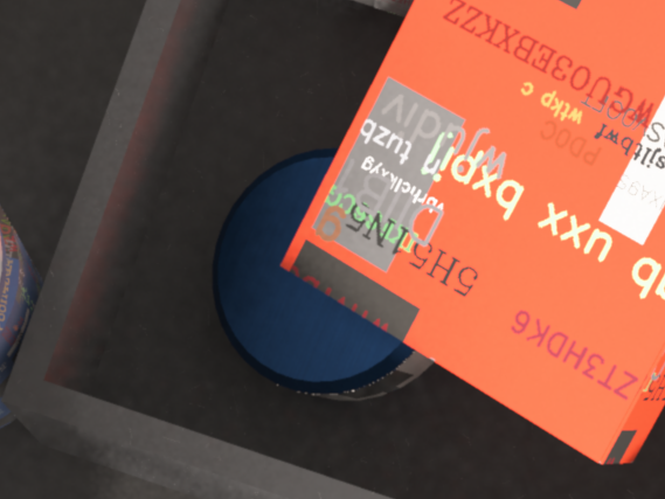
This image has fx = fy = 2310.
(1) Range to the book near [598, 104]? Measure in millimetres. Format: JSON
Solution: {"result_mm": 714}
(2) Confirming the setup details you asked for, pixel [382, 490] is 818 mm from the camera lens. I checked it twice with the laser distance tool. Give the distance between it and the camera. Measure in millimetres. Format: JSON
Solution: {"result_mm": 818}
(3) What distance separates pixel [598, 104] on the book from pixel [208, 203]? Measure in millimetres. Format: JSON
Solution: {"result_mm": 179}
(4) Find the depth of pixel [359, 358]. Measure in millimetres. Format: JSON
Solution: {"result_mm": 777}
